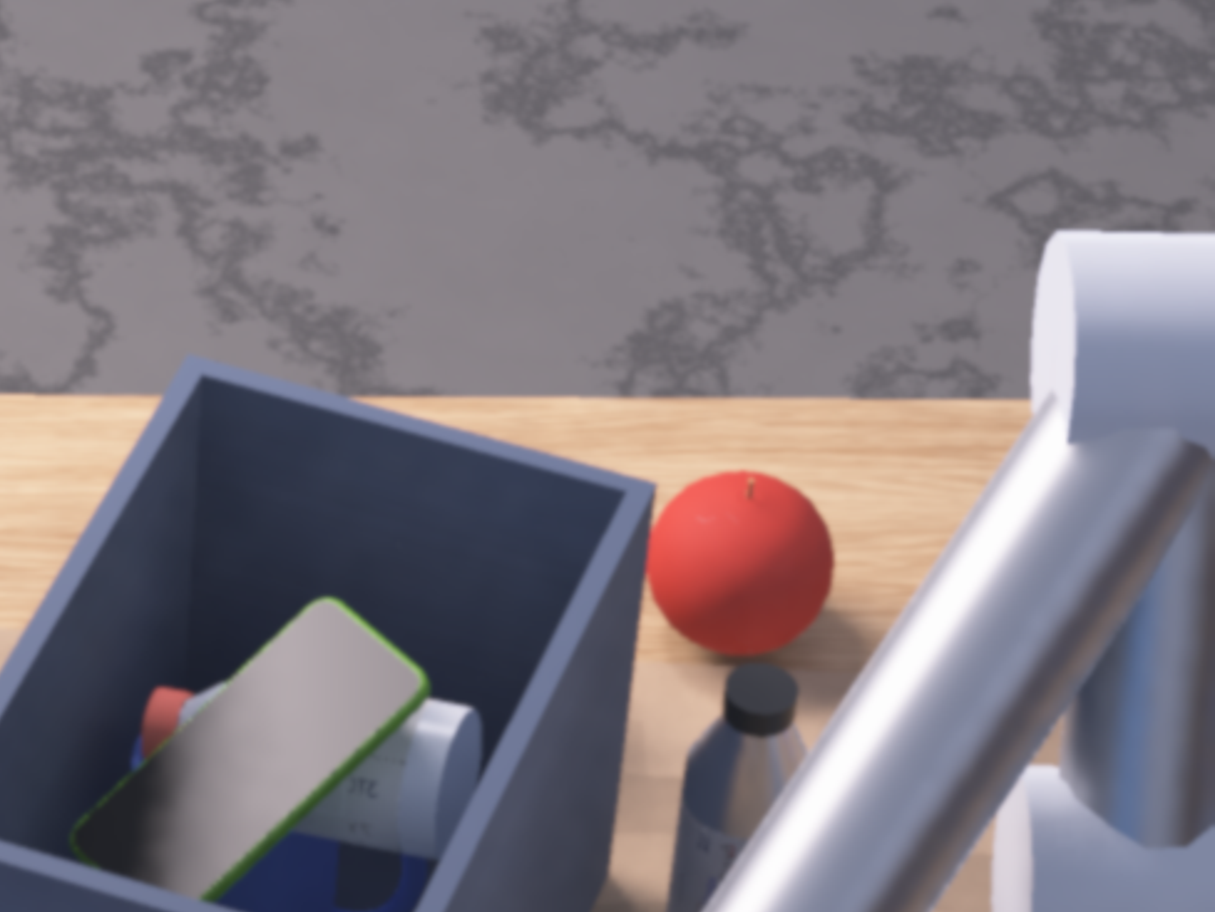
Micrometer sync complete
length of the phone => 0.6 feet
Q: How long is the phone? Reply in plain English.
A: You said it's 0.6 feet.
